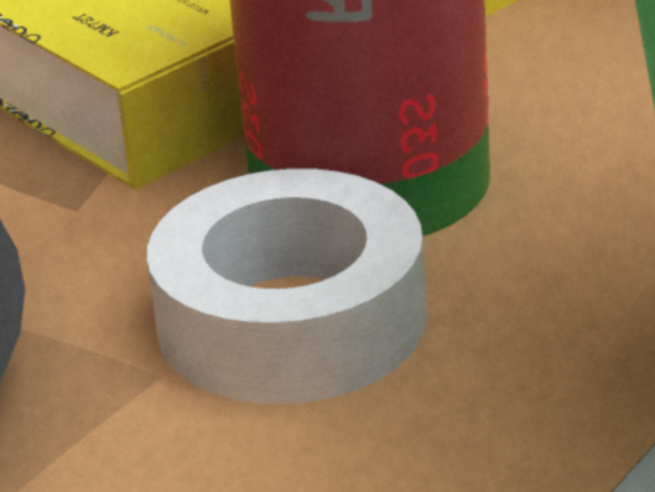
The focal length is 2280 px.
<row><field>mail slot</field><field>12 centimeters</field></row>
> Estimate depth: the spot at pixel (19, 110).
Estimated at 52.7 centimeters.
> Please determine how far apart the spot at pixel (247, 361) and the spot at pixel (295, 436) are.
Roughly 1.7 centimeters in a straight line.
